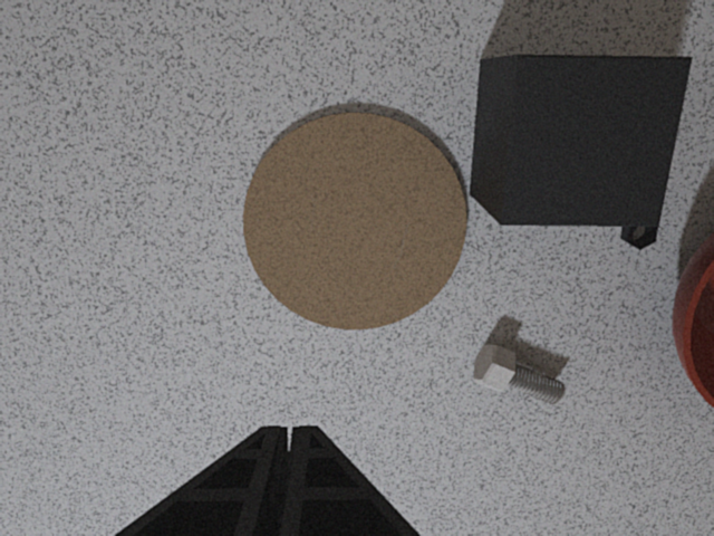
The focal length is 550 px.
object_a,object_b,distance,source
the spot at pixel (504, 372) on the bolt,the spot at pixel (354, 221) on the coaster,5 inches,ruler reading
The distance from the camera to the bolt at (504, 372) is 13 inches.
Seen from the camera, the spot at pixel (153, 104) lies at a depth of 12 inches.
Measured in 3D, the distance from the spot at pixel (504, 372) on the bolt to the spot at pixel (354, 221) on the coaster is 5 inches.
